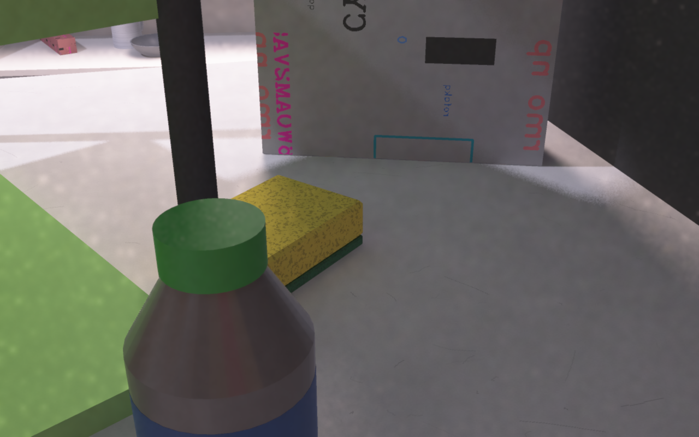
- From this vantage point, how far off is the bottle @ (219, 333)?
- 0.198 metres
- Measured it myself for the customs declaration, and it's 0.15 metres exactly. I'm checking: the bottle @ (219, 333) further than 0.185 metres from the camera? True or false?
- false
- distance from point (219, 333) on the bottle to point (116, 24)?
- 0.089 metres
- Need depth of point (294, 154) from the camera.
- 0.423 metres
